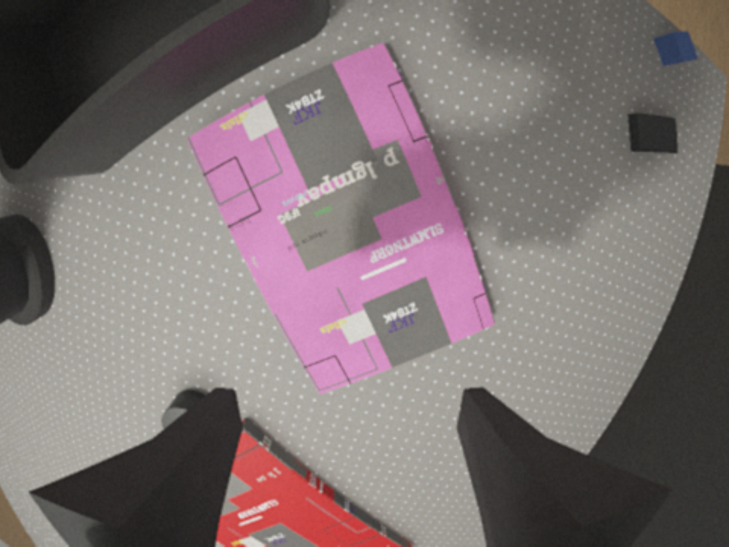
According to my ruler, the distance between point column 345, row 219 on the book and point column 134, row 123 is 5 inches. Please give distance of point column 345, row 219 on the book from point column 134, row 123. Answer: 5 inches
